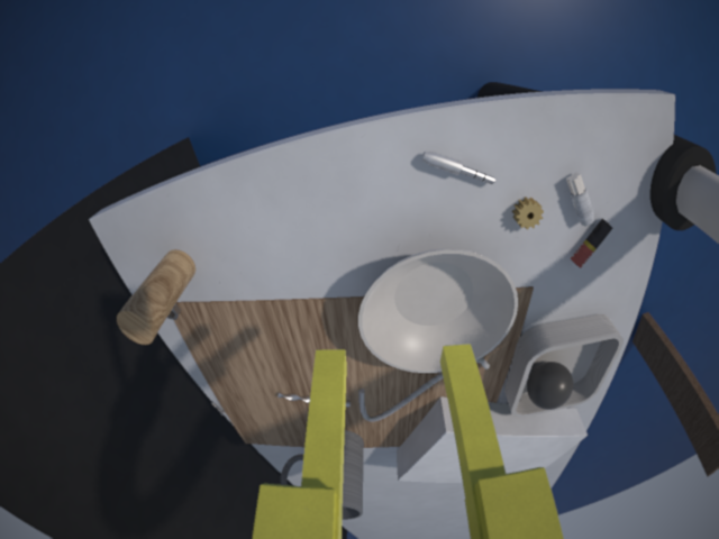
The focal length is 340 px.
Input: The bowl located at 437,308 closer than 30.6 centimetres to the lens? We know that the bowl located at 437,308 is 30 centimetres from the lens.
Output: yes
